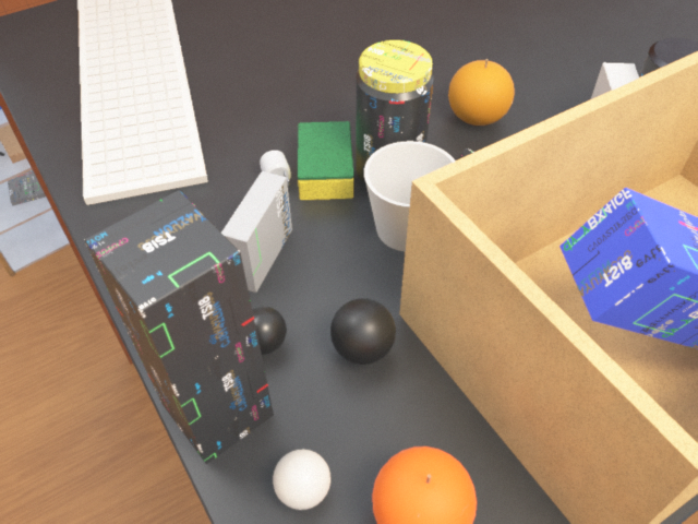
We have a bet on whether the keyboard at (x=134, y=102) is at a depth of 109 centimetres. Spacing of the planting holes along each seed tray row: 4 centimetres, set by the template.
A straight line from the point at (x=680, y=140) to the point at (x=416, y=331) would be 34 centimetres long.
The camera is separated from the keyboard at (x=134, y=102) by 80 centimetres.
